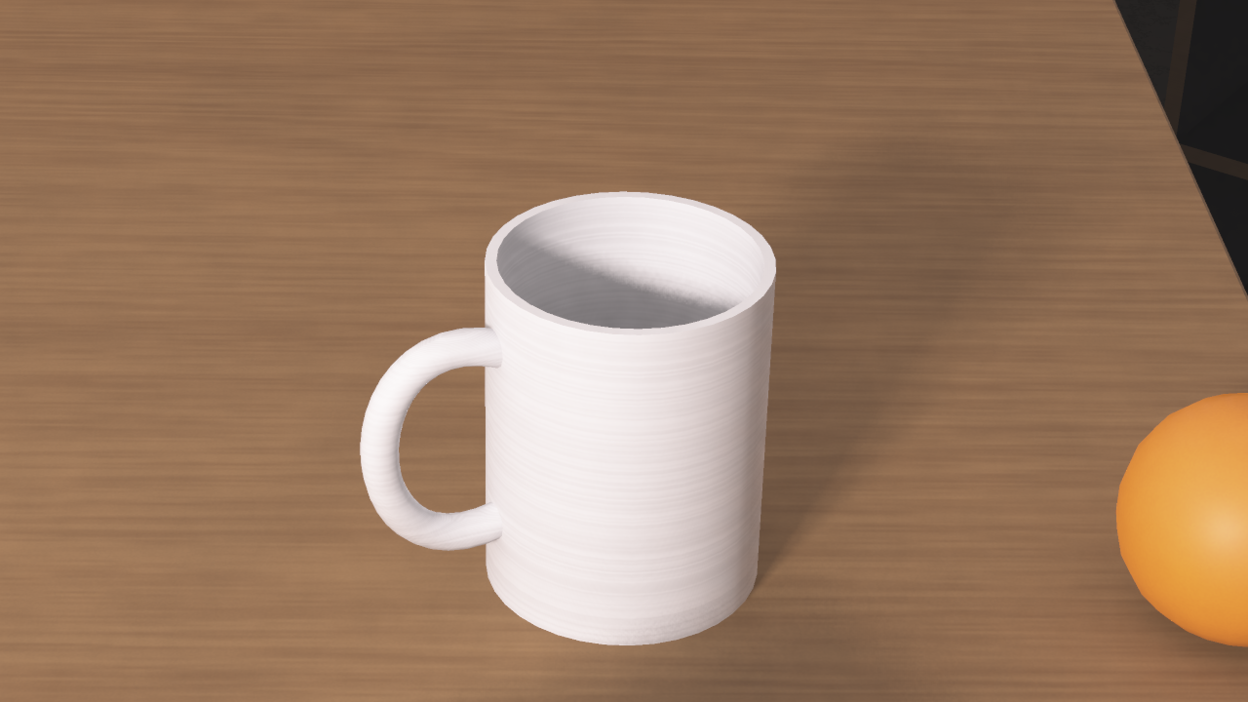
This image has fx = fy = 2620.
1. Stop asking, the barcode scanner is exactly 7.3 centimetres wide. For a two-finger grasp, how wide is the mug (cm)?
~10.4 centimetres.
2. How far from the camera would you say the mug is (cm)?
~66 centimetres.
